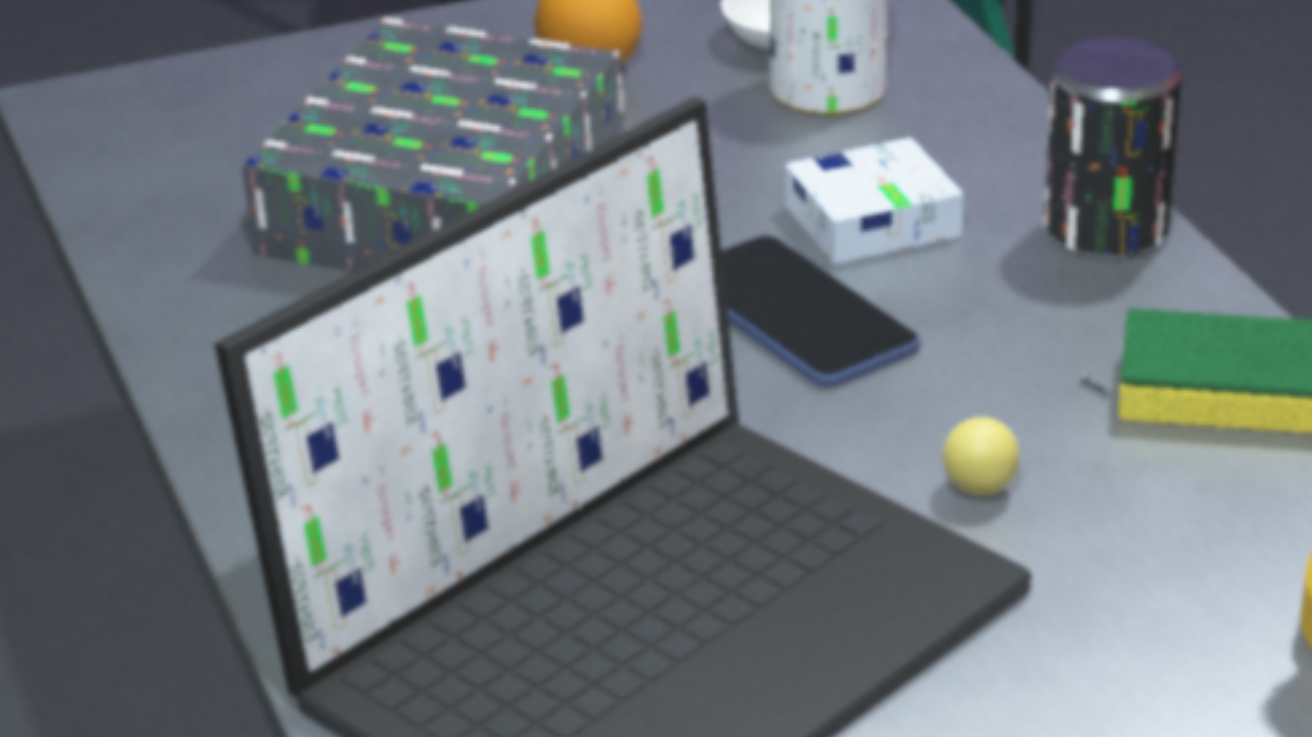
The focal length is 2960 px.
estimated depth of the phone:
1.66 meters
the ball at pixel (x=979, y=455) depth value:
1.51 meters
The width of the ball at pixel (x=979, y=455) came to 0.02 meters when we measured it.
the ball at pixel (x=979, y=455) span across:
0.02 meters
